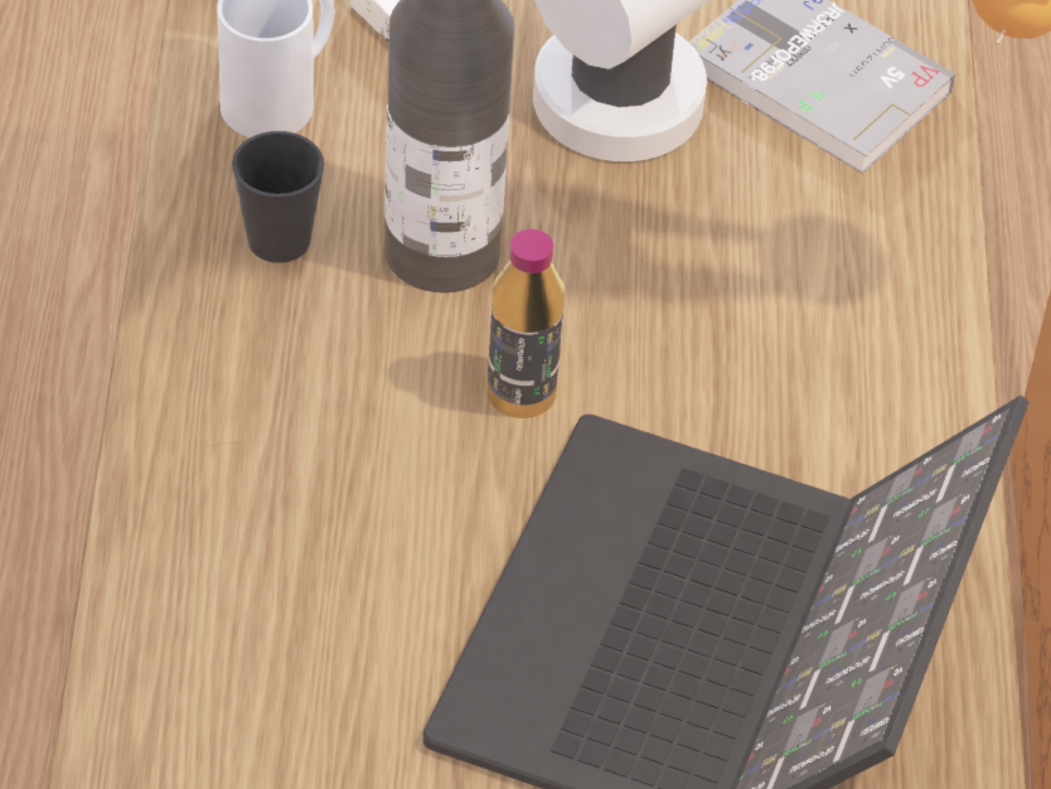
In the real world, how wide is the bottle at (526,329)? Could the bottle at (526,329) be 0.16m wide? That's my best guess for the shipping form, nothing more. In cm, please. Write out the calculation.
Depth ≈ 239.4 cm
Endpoints: (490, 321), (561, 326)
Size in pixels = √((561 - 490)² + (326 - 321)²) = 71 px
Focal length ≈ 3400 px
Actual size = depth · size in pixels / focal length = 239.4 · 71 / 3400 = 5.0 cm
